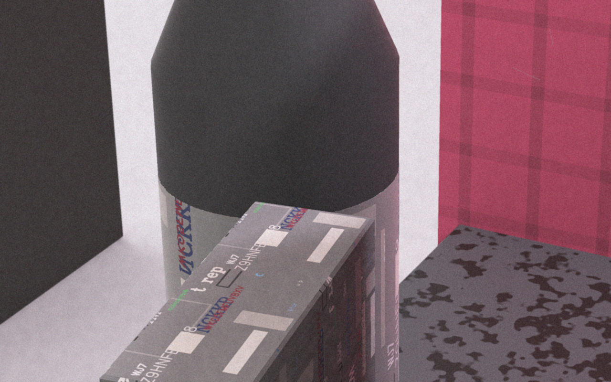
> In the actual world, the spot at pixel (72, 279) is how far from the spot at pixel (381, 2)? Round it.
137 centimetres.
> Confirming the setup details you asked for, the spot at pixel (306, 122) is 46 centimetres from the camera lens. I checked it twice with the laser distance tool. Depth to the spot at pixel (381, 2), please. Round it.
360 centimetres.
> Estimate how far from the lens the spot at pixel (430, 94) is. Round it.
311 centimetres.
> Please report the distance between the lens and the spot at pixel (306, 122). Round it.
46 centimetres.
